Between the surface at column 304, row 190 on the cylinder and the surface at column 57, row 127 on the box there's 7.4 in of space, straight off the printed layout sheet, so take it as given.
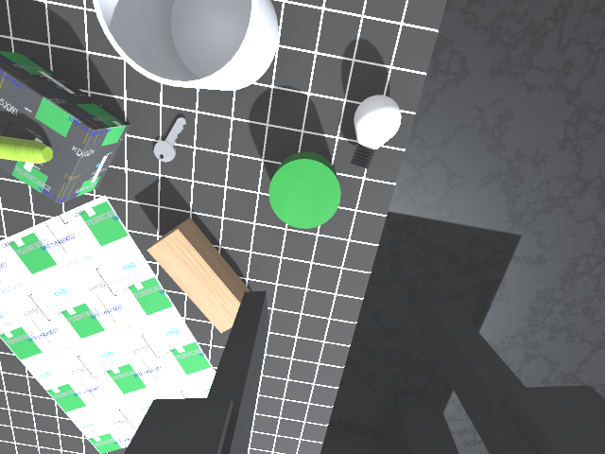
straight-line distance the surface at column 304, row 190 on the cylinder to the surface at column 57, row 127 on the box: 7.4 in
